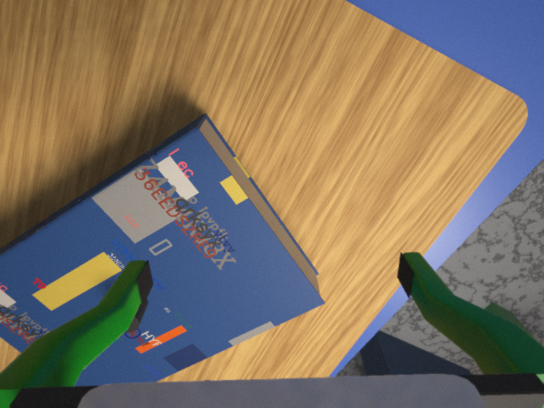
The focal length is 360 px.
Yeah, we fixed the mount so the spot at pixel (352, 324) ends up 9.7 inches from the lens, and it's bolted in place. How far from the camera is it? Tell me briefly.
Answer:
The distance between the lens and the spot at pixel (352, 324) is 9.7 inches.
